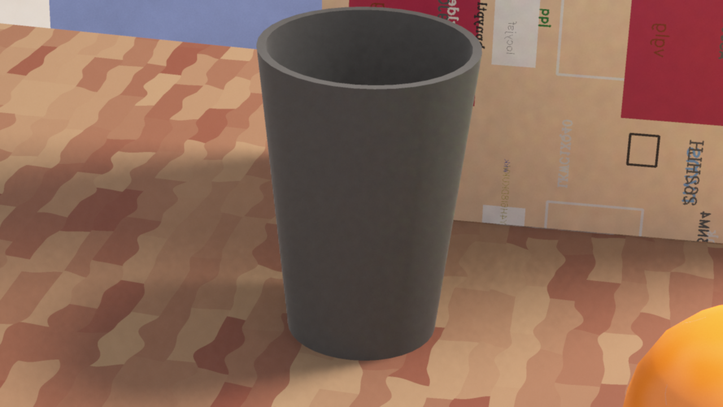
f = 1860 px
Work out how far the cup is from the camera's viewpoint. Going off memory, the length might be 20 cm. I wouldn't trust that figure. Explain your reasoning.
True span ≈ 11.9 cm
Edges: (364, 6), (403, 353)
Apparent span = sqrt((403 - 364)^2 + (353 - 6)^2) = 349 px
Distance from the camera = focal length * true span / apparent span = 1860 * 11.9 / 349 = 63.4 cm
